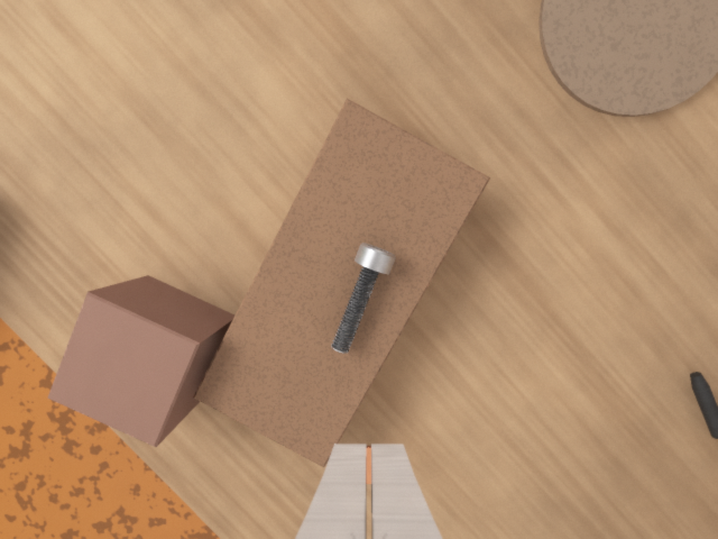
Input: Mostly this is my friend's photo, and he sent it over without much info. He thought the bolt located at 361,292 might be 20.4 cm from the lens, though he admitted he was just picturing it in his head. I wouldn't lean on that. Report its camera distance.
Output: Approximately 17.9 cm.
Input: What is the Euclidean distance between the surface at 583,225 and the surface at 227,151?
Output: 17.5 cm or so.
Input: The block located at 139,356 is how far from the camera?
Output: I'd estimate 18.1 cm.
